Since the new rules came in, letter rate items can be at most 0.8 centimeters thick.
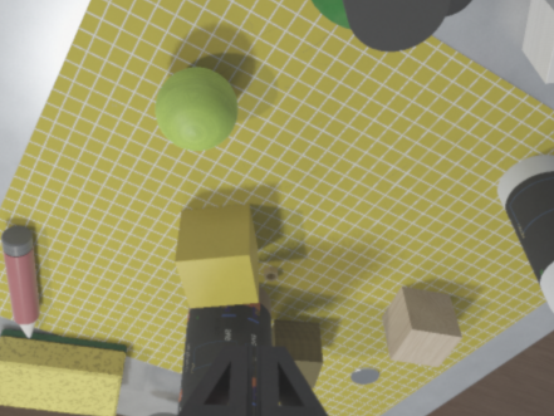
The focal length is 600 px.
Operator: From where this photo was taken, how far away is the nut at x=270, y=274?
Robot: 43.1 centimeters
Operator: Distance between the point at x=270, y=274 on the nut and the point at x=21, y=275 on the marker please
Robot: 16.9 centimeters
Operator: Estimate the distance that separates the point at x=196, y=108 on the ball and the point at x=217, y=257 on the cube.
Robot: 10.1 centimeters
